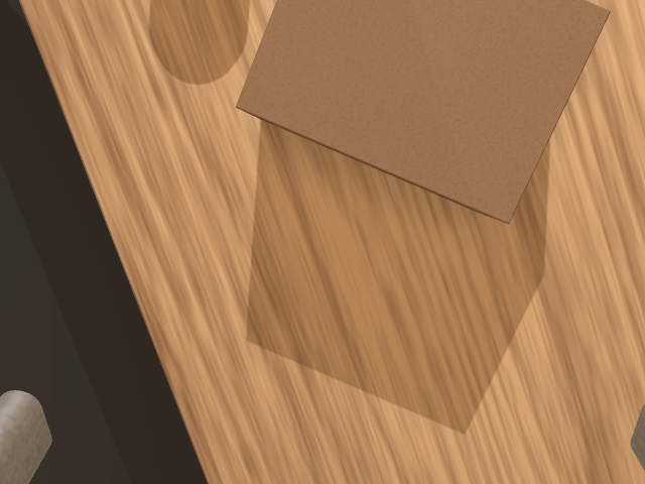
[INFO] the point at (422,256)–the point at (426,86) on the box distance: 14.3 centimetres
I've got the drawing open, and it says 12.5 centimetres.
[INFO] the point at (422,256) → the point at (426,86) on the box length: 12.5 centimetres
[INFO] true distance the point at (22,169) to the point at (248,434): 45.9 centimetres
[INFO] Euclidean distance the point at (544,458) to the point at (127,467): 49.6 centimetres
